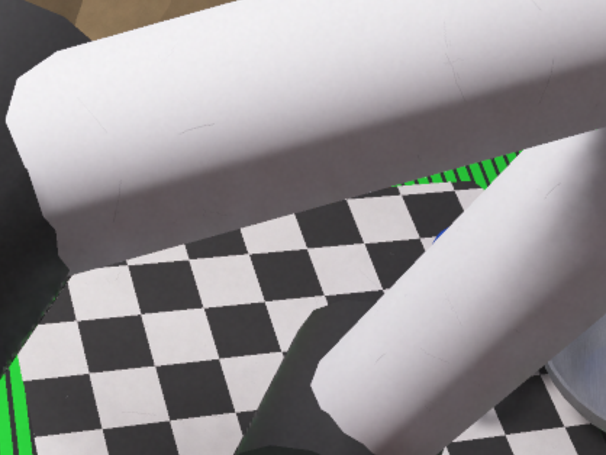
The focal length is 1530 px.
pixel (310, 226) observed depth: 1.113 meters
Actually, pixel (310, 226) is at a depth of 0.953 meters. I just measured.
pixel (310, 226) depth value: 0.953 meters
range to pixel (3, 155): 0.401 meters
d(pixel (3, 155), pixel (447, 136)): 0.119 meters
